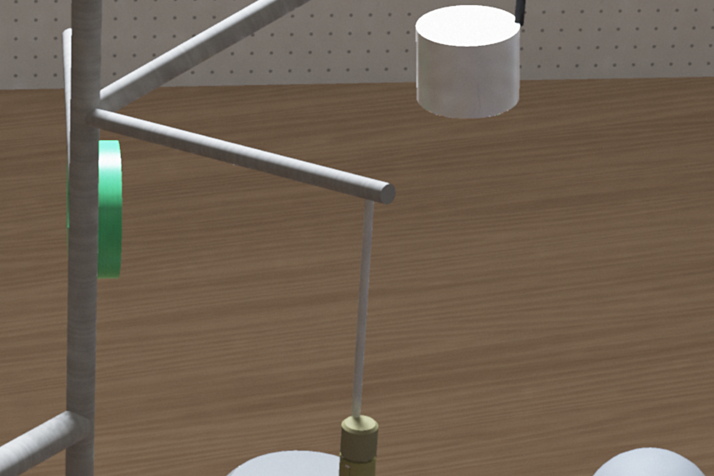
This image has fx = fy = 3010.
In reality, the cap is 37 millimetres wide.
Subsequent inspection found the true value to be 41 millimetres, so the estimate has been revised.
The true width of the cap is 41 millimetres.
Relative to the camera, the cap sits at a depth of 1198 millimetres.
